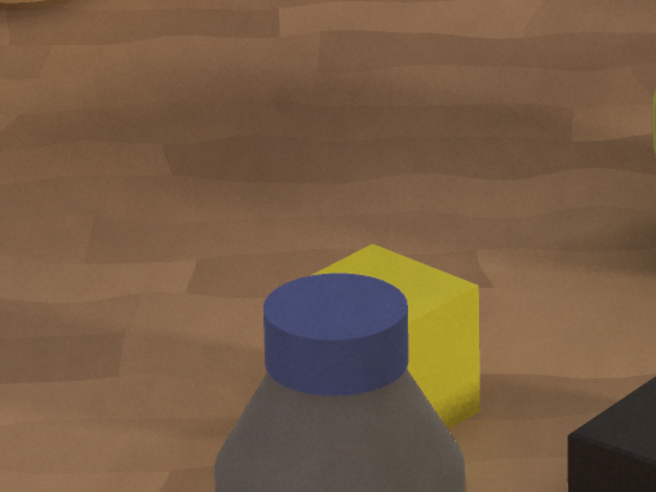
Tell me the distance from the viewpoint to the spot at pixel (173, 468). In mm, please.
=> It's 1350 mm away.
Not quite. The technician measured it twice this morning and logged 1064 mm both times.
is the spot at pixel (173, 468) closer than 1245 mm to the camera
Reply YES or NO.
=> YES
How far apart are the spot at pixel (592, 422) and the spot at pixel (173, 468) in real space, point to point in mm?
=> I get 84 mm.
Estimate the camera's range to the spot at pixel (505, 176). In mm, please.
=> The camera is 1173 mm from the spot at pixel (505, 176).
